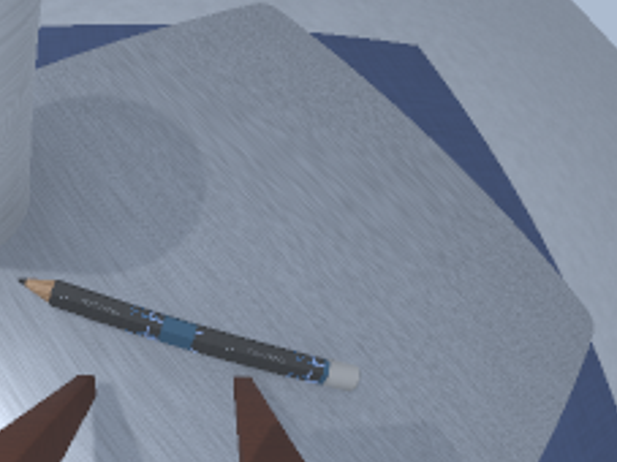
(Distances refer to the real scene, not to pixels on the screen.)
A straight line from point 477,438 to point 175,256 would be 14.2cm long.
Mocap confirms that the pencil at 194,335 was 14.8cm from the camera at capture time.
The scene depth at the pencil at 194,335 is 14.8cm.
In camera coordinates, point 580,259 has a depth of 152.2cm.
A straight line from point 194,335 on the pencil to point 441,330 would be 10.8cm long.
